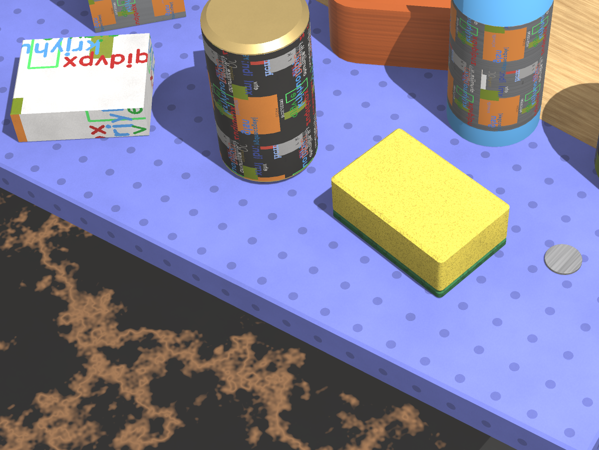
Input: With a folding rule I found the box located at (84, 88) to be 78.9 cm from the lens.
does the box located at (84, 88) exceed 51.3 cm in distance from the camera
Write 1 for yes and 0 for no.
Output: 1
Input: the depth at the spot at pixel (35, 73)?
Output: 80 cm
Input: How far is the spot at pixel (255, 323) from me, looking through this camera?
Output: 140.8 cm
